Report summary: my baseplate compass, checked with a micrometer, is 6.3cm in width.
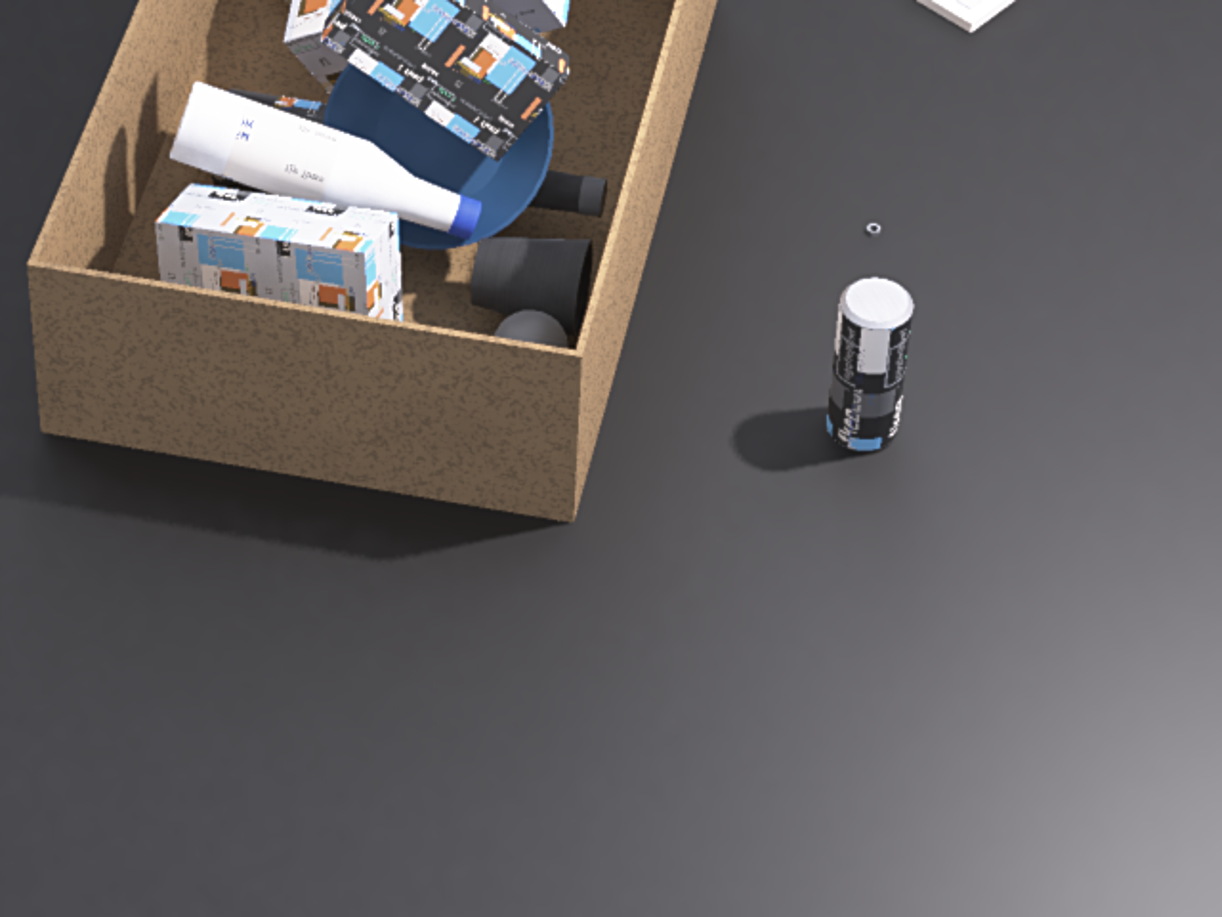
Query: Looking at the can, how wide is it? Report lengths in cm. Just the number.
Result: 5
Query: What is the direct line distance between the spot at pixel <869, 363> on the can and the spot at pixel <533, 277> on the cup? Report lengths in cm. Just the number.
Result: 27
